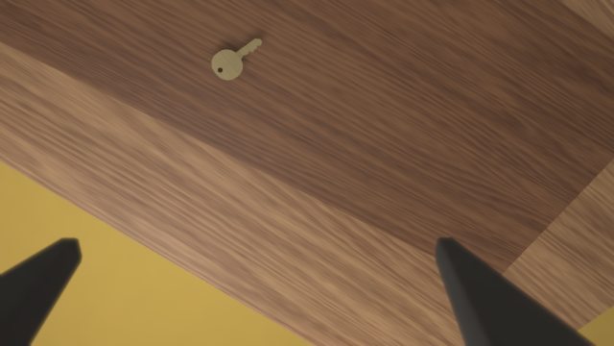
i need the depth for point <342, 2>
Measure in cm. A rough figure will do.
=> The scene depth at point <342, 2> is 36cm.
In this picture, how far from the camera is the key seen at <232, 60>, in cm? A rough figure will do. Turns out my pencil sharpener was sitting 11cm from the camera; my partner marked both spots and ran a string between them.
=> The z-distance from the camera to the key seen at <232, 60> is 38cm.
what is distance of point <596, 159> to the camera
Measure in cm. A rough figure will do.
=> Along the camera's viewing axis, point <596, 159> is 42cm out.
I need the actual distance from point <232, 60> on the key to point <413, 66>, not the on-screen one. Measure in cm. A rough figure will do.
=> The direct distance between point <232, 60> on the key and point <413, 66> works out to 14cm.
